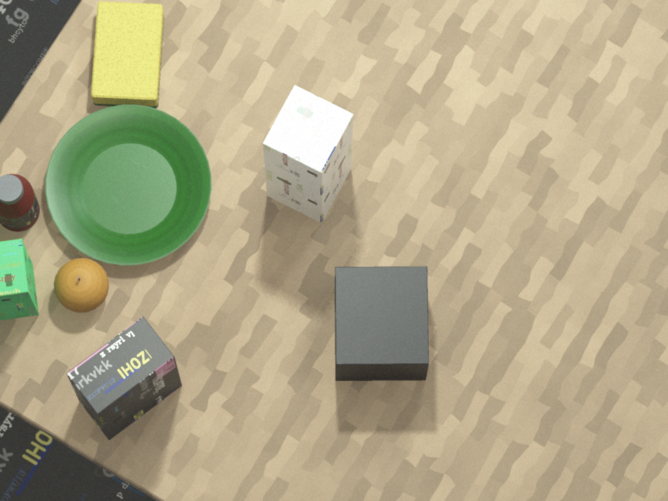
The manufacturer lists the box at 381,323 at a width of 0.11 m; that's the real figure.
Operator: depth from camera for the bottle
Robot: approximately 3.27 m
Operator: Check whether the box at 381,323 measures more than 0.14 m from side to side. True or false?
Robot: false
